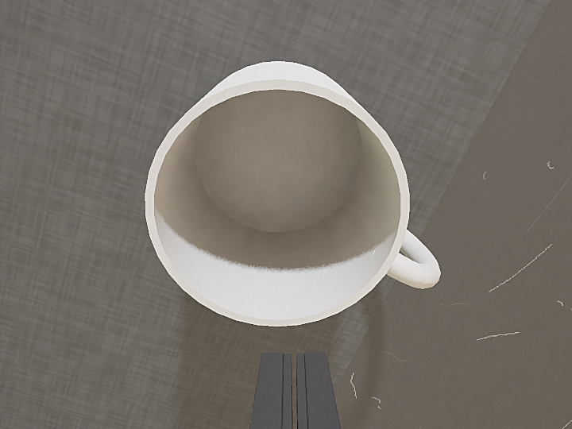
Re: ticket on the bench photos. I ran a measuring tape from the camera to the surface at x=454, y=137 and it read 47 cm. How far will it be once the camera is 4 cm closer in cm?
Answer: 43 cm
